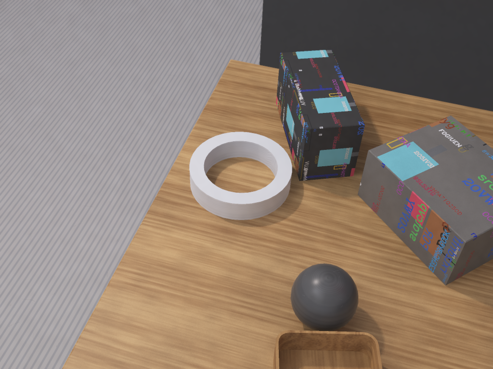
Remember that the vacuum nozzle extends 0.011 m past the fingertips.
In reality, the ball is 0.05 m wide.
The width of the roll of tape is 0.1 m.
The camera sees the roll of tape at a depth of 0.59 m.
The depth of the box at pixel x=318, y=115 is 0.61 m.
